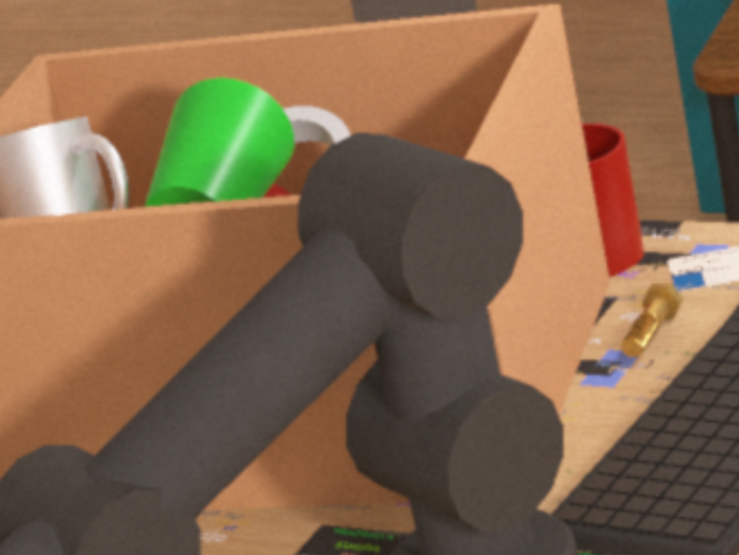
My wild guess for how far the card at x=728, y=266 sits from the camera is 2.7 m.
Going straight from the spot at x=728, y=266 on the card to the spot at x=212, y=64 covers 0.4 m.
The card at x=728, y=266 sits 2.13 m from the camera.
